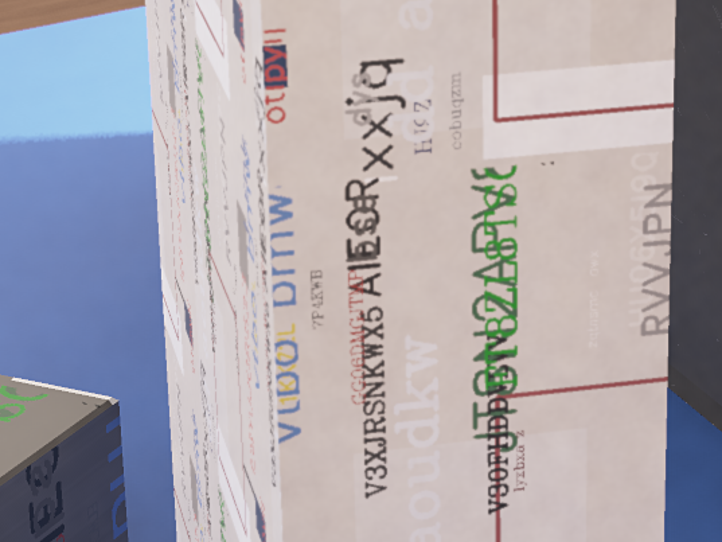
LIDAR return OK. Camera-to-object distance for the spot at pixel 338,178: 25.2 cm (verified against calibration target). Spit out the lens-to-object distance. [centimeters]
25.2 cm

